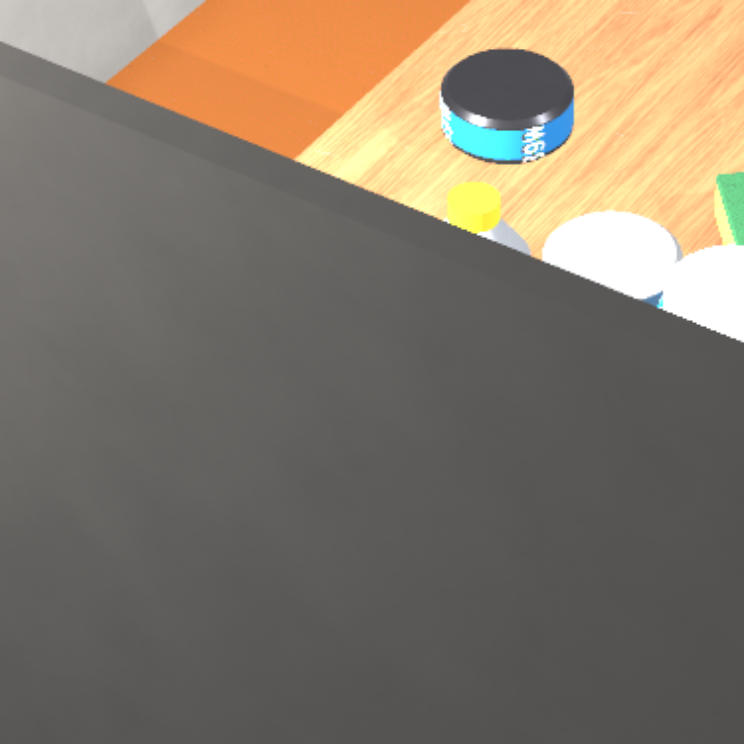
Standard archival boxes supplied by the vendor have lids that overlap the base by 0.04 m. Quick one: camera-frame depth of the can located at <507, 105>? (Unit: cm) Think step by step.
Actual span ≈ 8.2 cm
Edges: (442, 105), (572, 105)
Span in pixels = 572 − 442 = 130 px
Focal length ≈ 3280 px
Depth = focal length × actual span ÷ span in pixels = 3280 × 8.2 ÷ 130 = 206.9 cm
